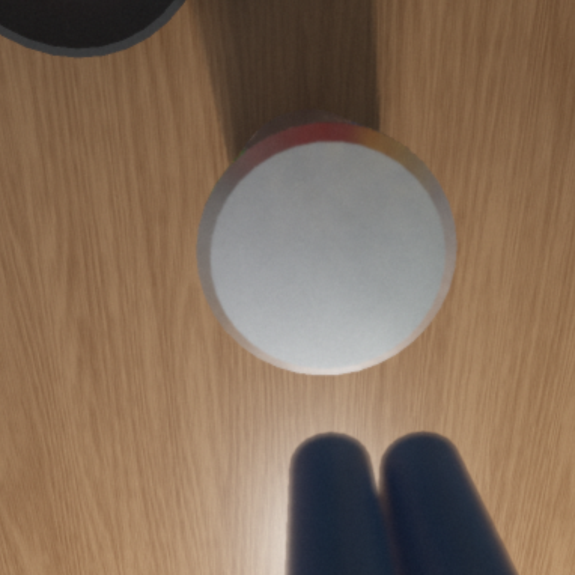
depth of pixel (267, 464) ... 30 cm
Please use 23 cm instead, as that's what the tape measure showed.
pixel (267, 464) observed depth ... 23 cm
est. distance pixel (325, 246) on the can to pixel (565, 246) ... 13 cm
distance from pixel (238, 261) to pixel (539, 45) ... 14 cm
